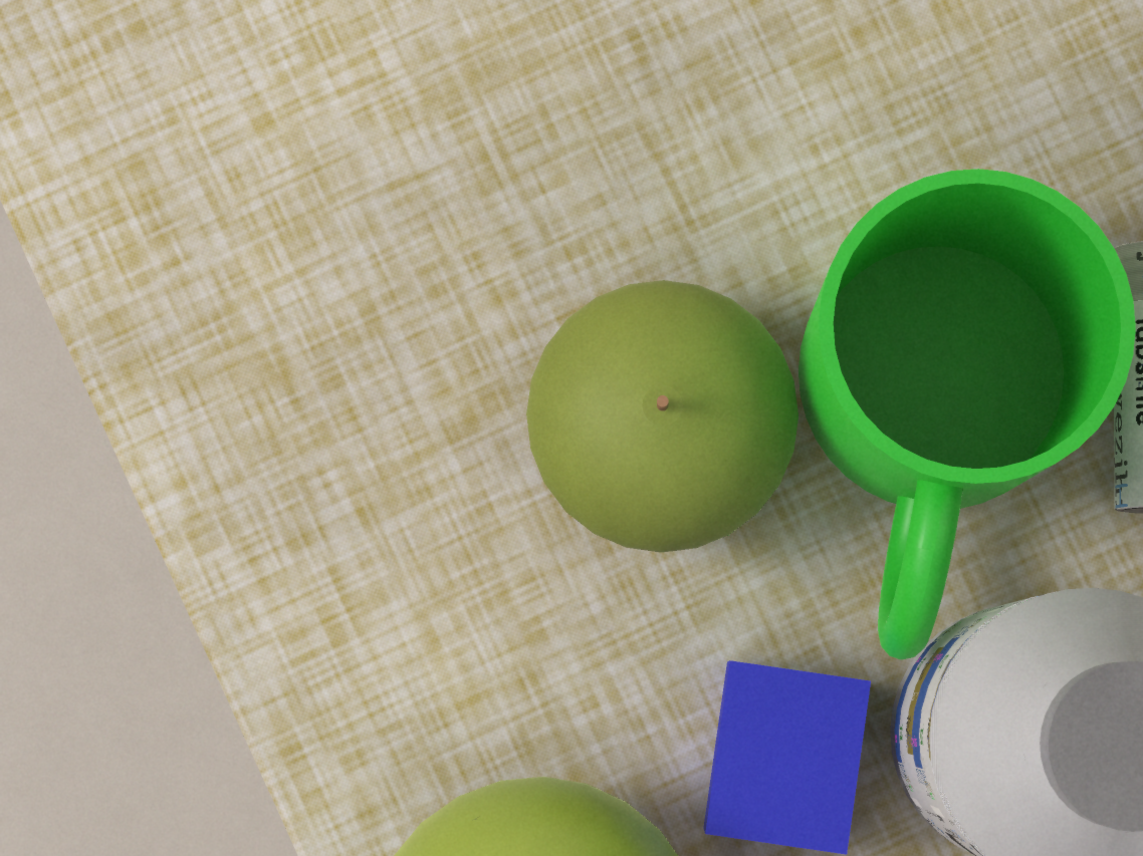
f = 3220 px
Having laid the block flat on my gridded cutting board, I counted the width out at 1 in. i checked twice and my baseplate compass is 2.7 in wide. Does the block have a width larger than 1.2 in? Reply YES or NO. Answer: NO.
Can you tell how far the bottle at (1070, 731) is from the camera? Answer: About 17.7 in.
